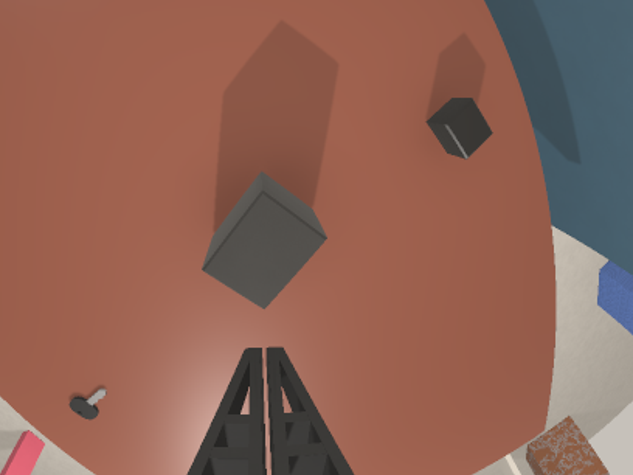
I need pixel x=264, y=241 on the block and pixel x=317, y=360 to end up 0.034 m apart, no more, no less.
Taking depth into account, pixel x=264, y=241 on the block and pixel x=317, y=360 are 0.12 m apart.
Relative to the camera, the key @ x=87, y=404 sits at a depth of 0.208 m.
